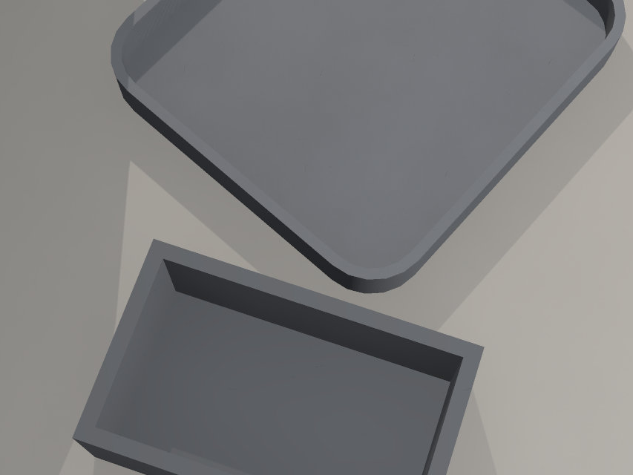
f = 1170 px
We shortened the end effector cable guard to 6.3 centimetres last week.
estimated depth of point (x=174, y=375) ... 50.5 centimetres.
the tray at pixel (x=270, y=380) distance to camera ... 50.5 centimetres.
